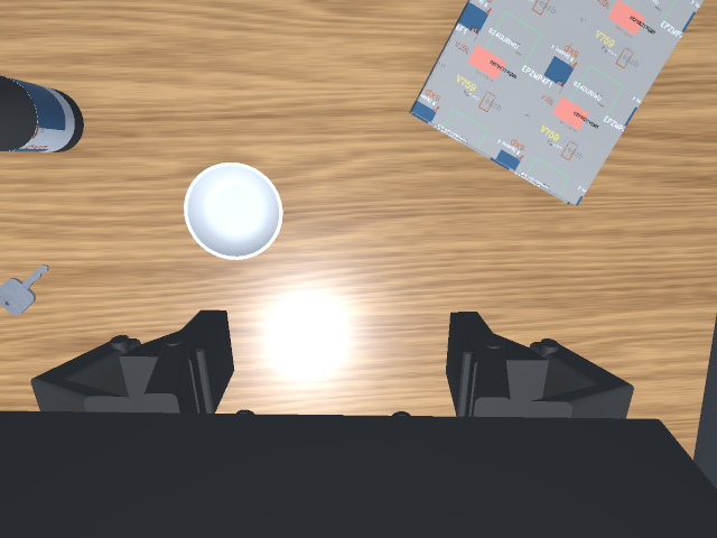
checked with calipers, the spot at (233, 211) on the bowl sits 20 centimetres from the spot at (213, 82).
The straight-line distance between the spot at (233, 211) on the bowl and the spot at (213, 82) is 20 centimetres.
